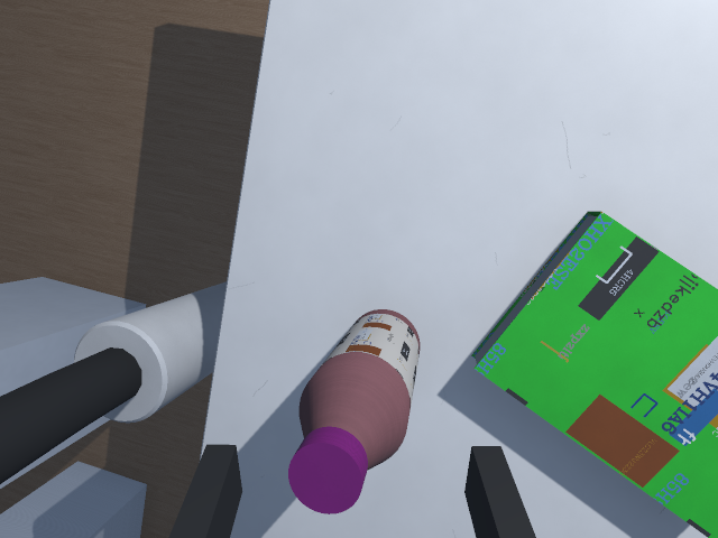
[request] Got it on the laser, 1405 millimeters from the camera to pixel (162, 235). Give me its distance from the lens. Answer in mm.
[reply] 1405 millimeters
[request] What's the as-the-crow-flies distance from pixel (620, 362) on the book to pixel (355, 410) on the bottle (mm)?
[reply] 193 millimeters
